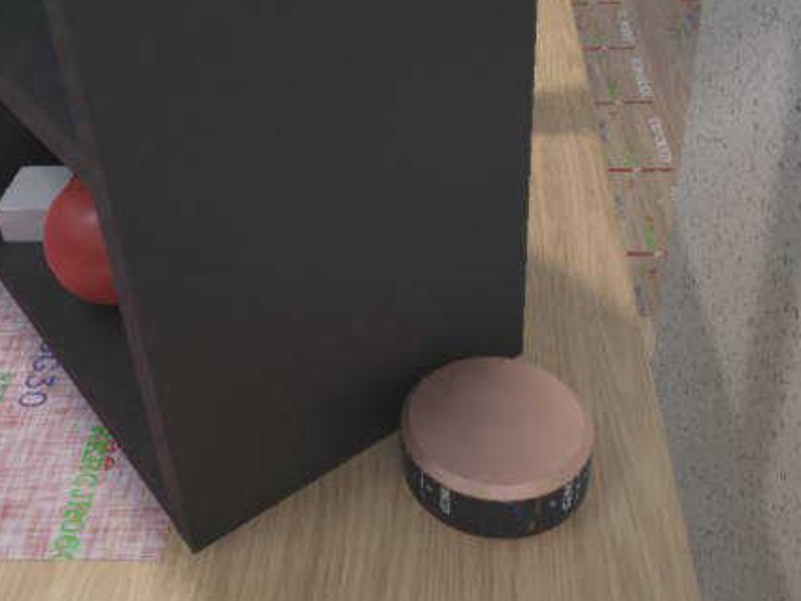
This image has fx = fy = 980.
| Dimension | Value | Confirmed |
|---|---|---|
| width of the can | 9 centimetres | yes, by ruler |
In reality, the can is 9 centimetres wide.
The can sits 47 centimetres from the camera.
